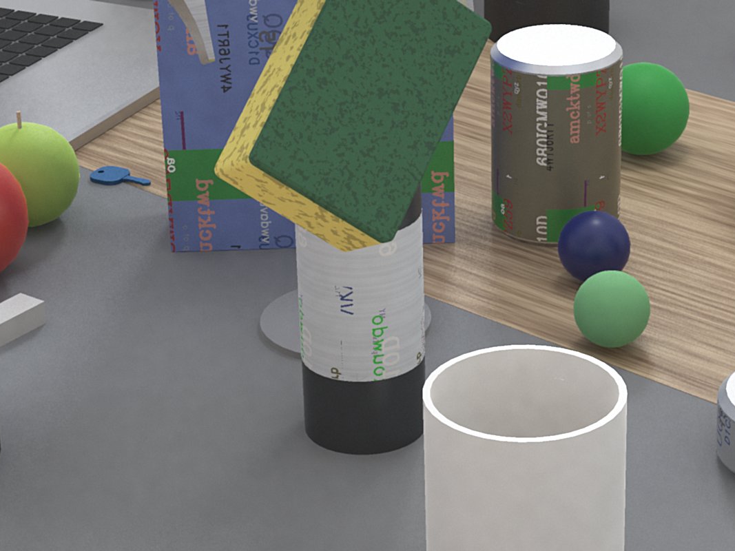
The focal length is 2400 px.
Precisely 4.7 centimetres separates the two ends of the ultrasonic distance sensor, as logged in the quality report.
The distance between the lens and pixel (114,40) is 167 centimetres.
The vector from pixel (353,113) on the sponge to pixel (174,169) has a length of 57 centimetres.
